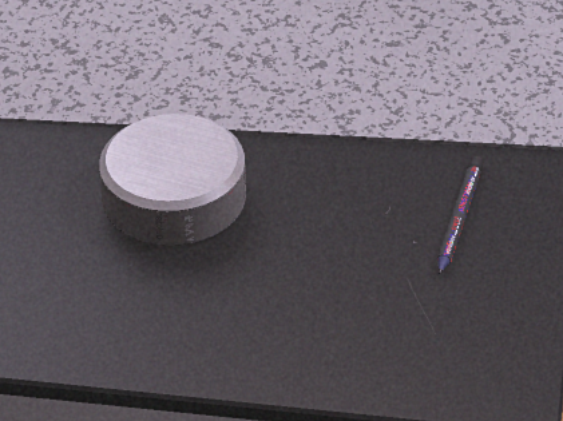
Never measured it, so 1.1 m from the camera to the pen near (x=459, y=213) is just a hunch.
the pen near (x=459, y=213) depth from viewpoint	1.49 m
